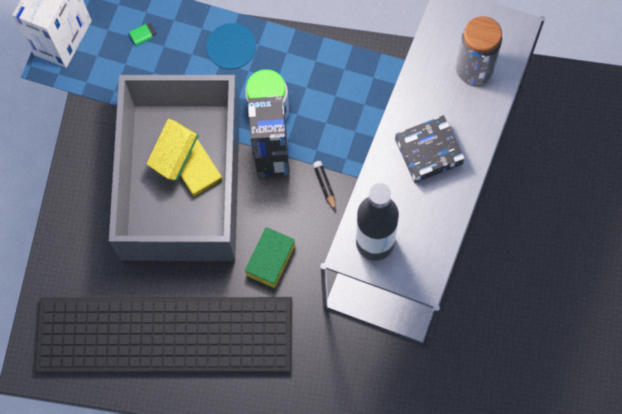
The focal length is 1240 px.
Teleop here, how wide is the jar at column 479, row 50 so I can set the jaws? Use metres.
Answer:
0.06
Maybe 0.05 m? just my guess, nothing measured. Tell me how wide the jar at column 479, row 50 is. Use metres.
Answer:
0.06
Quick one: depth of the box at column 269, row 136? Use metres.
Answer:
2.03
